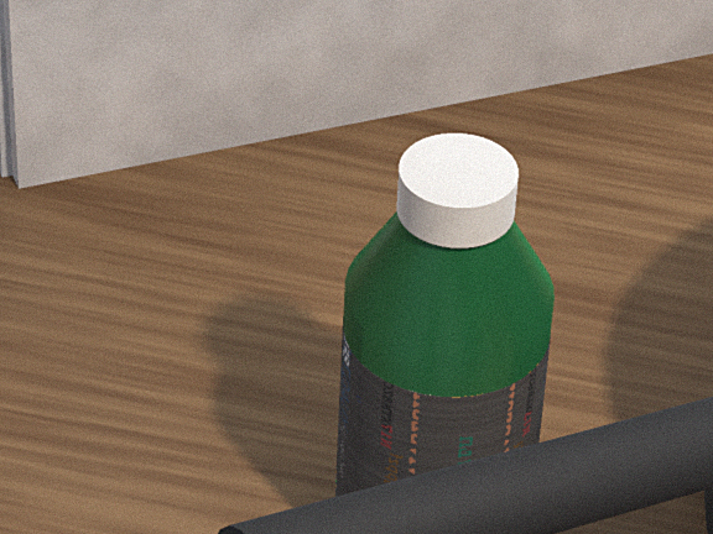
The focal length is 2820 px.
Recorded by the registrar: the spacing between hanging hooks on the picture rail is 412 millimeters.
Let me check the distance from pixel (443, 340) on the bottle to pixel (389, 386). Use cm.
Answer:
About 2.2 centimeters.
